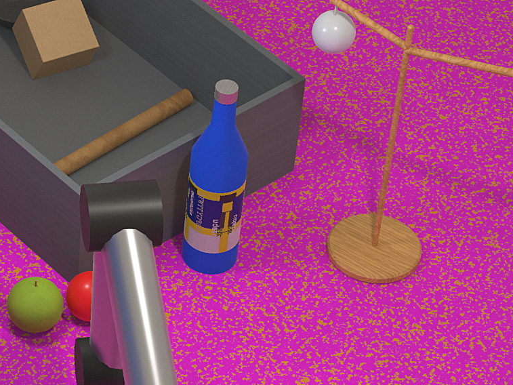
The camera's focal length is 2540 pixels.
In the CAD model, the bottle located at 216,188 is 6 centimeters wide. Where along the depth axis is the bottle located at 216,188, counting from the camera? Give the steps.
True span = 6.0 cm (from the question)
Edge pixels: (189, 174), (245, 179)
Apparent span = sqrt((245 - 189)^2 + (179 - 174)^2) = 56 px
Distance from the camera = focal length * true span / apparent span = 2540 * 6.0 / 56 = 272.1 cm
